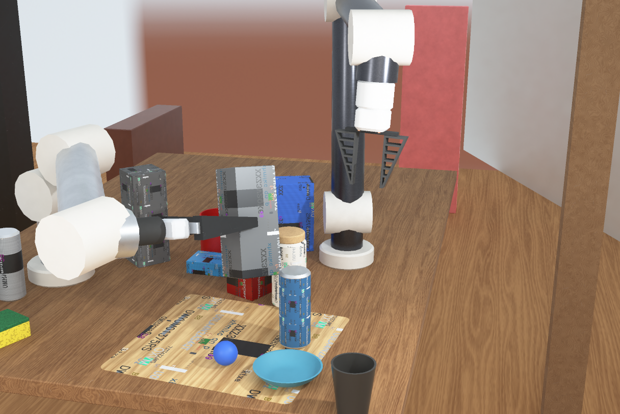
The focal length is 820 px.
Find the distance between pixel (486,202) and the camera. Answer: Approximately 507.2 centimeters.
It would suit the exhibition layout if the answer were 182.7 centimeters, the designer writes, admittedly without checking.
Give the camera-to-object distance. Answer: Approximately 507.2 centimeters.
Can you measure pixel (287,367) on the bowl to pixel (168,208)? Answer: Approximately 91.4 centimeters.
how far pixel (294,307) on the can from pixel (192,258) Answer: Approximately 42.1 centimeters.
